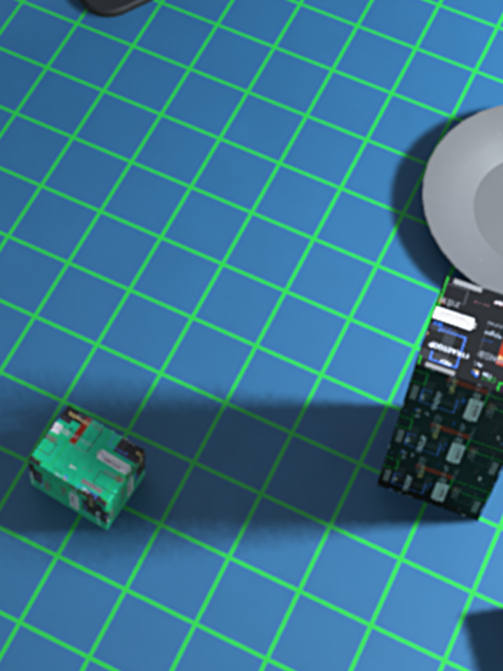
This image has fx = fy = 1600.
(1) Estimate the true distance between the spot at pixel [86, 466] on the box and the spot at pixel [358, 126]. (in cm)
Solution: 39.7 centimeters
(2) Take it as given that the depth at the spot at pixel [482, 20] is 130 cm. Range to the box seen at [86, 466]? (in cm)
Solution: 104.4 centimeters
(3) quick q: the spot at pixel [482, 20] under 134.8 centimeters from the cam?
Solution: yes
